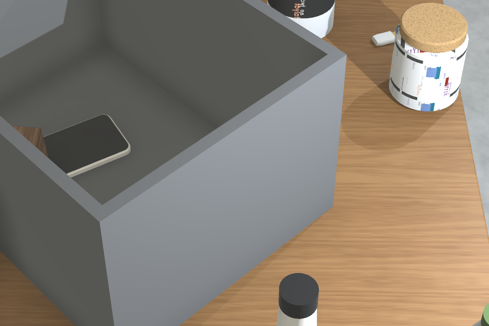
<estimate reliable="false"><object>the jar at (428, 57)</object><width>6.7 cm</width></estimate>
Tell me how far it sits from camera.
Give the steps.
True size: about 8.2 cm
Edge pixels: (393, 52), (464, 62)
Size in the image = sqrt((464 - 393)^2 + (62 - 52)^2) = 72 px
Focal length: about 1050 px
Distance = focal length * true size / size in the image = 1050 * 8.2 / 72 = 119.6 cm
